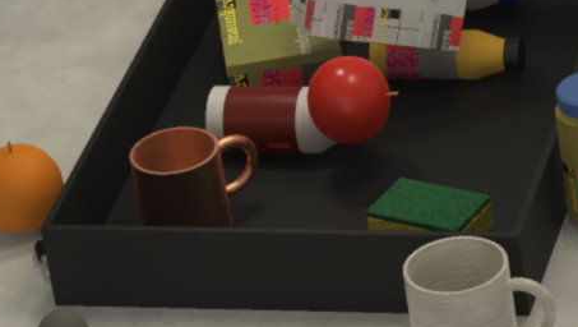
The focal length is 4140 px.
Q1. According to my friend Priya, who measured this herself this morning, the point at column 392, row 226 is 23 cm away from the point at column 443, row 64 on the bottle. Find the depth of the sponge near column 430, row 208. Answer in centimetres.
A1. 297

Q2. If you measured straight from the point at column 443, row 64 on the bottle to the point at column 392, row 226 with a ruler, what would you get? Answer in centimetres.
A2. 23

